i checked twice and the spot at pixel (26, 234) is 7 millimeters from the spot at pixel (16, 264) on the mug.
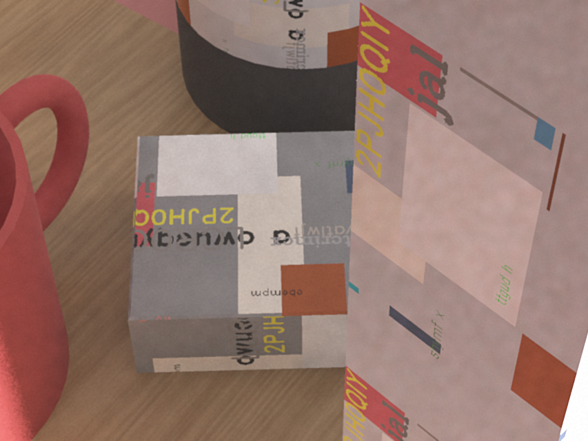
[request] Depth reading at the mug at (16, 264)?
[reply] 302 millimeters
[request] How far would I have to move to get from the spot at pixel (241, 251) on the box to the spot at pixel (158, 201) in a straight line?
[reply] 27 millimeters
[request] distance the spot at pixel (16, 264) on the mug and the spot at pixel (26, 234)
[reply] 7 millimeters
